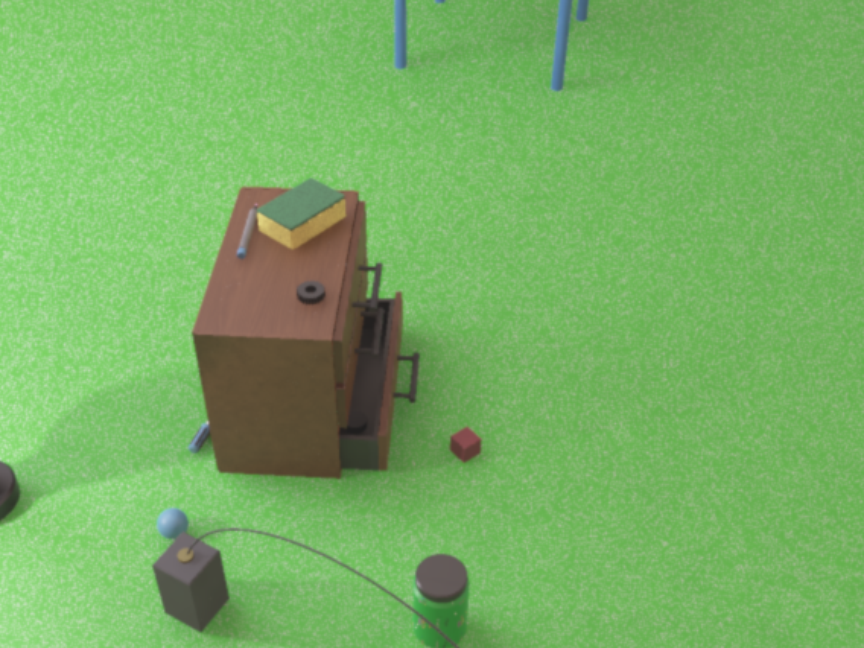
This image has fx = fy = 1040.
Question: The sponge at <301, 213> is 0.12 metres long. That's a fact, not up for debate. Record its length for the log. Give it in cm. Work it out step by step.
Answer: Real size = 12.0 cm (your figure)
No estimate is needed, so the answer is 12.0 cm.
